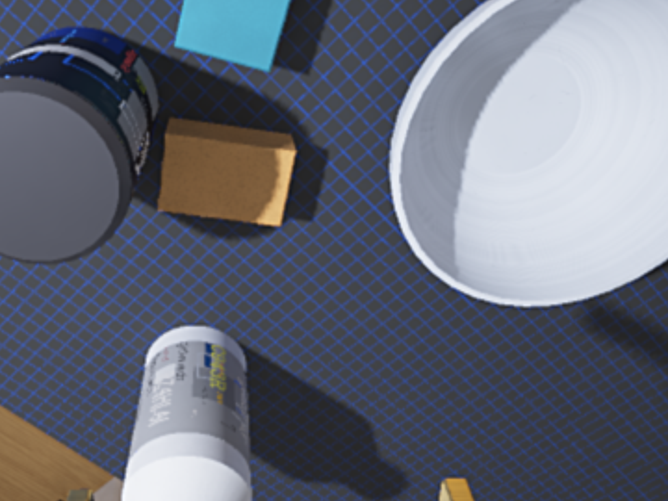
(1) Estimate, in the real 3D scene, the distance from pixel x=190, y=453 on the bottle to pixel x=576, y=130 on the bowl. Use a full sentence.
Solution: The Euclidean distance from pixel x=190, y=453 on the bottle to pixel x=576, y=130 on the bowl measures 0.26 metres.
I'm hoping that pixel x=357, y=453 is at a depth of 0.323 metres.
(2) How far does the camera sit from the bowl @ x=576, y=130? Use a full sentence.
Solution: Measured from the camera, the bowl @ x=576, y=130 is 0.352 metres away.
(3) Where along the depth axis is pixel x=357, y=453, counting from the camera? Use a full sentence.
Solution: The depth of pixel x=357, y=453 is 0.456 metres.
